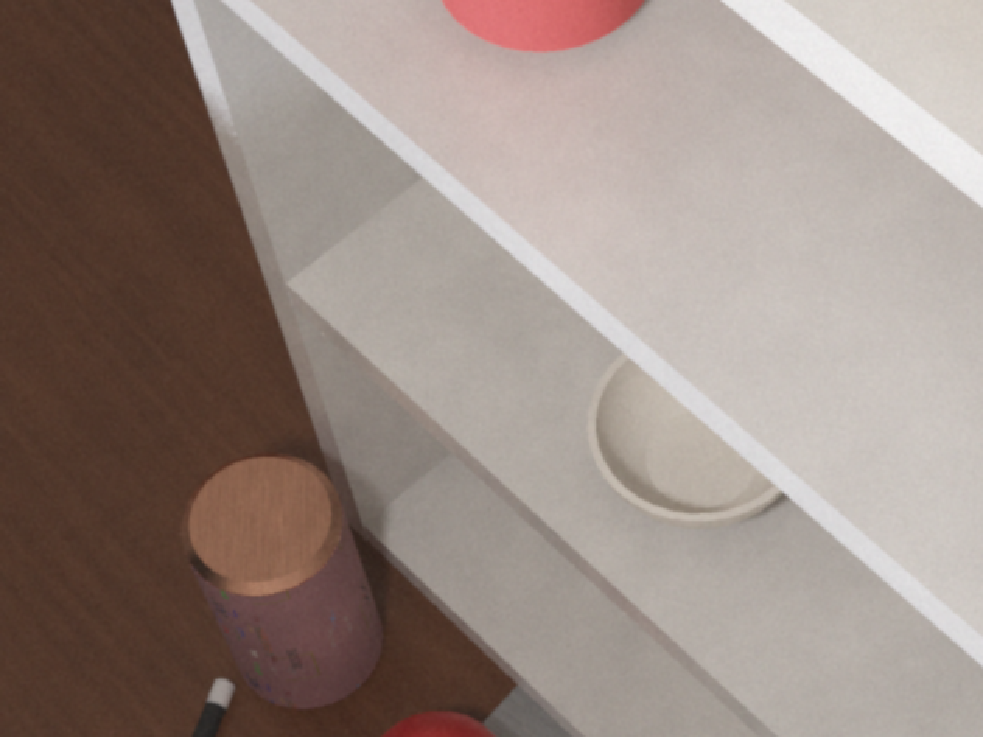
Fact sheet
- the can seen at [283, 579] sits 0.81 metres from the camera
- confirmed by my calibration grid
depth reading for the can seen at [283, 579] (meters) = 0.81
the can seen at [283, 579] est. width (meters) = 0.05
